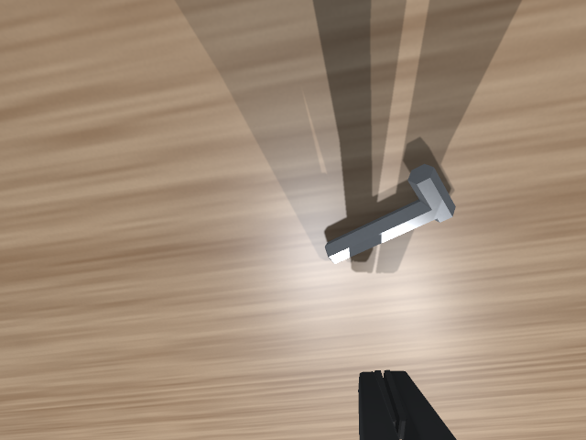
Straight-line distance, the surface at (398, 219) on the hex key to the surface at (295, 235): 2.8 centimetres.
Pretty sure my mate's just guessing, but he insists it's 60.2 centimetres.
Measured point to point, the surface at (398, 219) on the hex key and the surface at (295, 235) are 2.8 centimetres apart.
